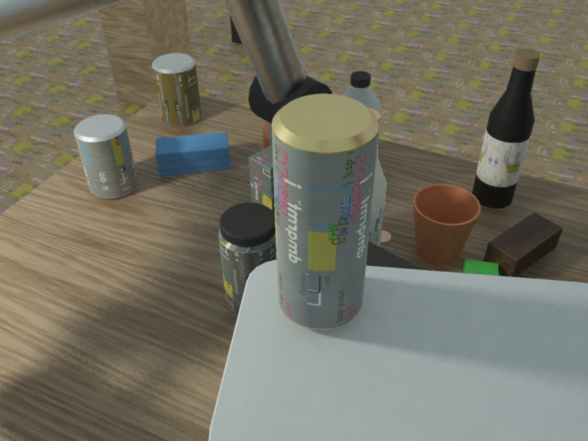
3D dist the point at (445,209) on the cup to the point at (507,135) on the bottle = 0.131 m
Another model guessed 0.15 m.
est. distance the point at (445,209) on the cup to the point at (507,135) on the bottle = 0.131 m
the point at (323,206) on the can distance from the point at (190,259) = 0.55 m
